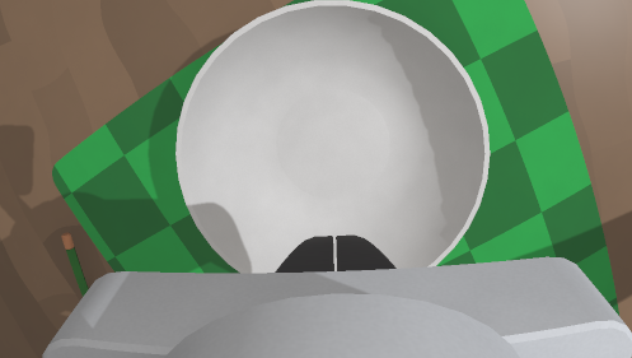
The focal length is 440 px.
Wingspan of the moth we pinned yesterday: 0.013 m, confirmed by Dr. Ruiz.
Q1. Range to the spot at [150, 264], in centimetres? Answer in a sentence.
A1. The spot at [150, 264] sits about 30.3 centimeters away.

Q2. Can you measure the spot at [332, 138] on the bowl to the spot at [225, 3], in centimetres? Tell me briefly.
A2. Around 10.5 centimeters.

